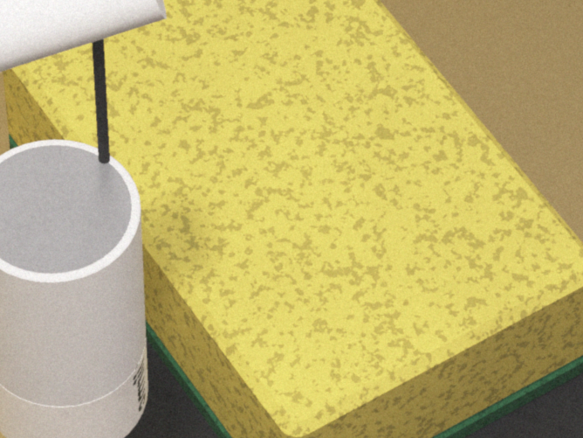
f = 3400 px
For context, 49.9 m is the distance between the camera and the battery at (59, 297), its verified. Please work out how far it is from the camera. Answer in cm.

About 49.9 cm, going by the photo. Is 49.9 m a typo?

